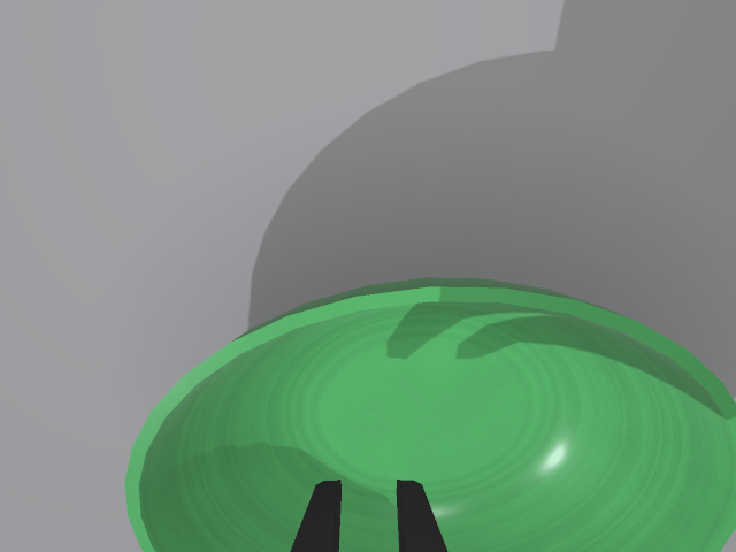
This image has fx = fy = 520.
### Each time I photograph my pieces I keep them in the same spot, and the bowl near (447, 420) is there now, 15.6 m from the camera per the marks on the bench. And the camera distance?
15.6 m can't be right. It looks like about 15.6 cm.

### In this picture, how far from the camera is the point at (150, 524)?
12.5 cm.

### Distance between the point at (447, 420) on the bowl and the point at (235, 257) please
7.9 cm.

